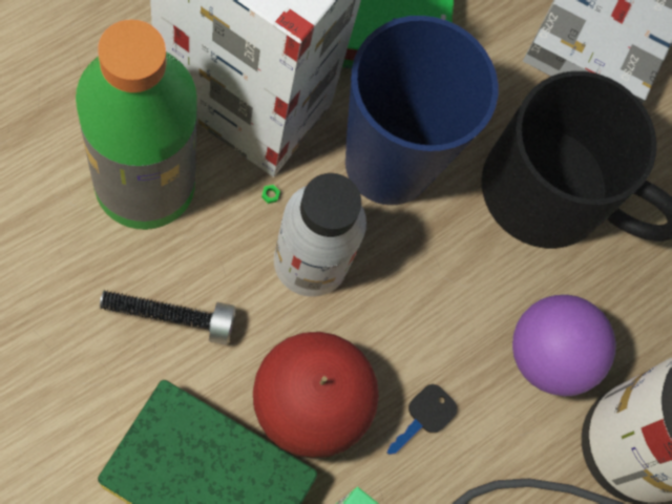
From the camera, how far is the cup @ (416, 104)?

~66.3cm

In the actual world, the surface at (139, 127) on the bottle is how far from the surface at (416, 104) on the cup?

~19.2cm

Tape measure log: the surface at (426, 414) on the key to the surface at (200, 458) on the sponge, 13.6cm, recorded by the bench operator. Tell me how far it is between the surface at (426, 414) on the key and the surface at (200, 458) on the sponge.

13.6cm

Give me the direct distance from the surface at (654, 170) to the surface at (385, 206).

~17.9cm

